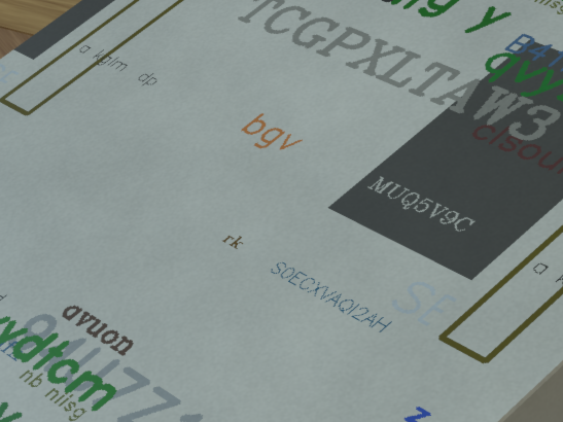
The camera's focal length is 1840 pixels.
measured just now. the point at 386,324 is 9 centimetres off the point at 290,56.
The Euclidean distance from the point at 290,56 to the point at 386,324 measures 9 centimetres.
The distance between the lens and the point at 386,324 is 33 centimetres.
